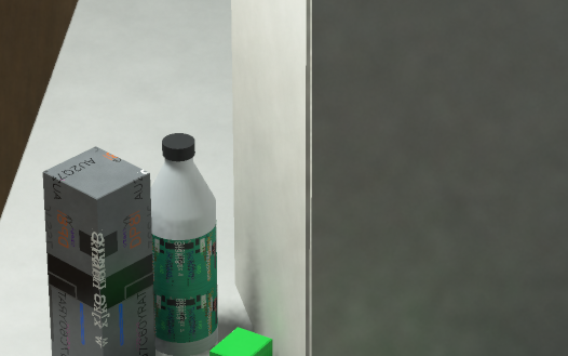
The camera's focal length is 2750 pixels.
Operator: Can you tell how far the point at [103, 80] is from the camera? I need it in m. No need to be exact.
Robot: 3.1
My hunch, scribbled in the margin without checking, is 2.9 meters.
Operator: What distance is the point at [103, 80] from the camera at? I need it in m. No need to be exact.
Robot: 3.1
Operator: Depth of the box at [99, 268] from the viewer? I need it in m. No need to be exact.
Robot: 2.5
